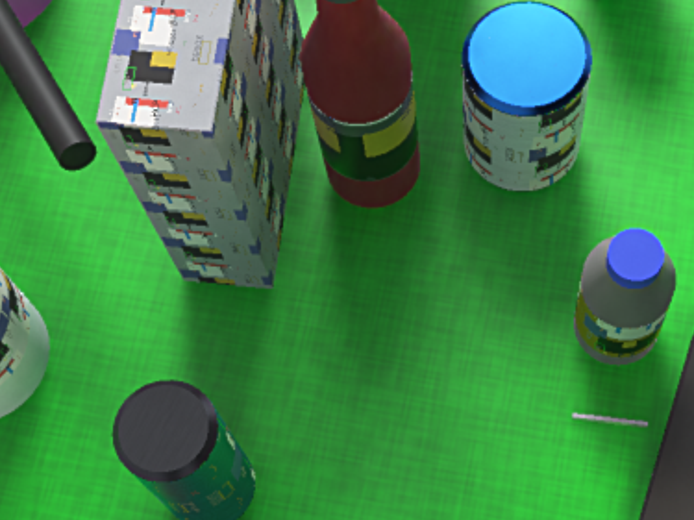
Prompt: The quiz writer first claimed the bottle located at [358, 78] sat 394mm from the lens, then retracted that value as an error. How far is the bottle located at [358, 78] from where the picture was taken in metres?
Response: 0.758

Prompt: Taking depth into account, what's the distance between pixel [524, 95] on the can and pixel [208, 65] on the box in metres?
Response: 0.191

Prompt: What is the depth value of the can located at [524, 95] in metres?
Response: 0.796

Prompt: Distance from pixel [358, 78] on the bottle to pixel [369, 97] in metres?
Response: 0.015

